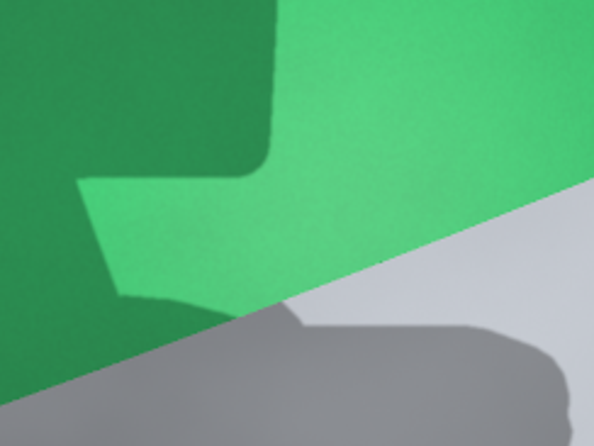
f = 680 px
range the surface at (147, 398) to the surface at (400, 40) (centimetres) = 8
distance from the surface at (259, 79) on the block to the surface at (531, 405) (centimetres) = 10
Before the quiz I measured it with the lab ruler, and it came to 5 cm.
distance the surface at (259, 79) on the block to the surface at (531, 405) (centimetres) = 5
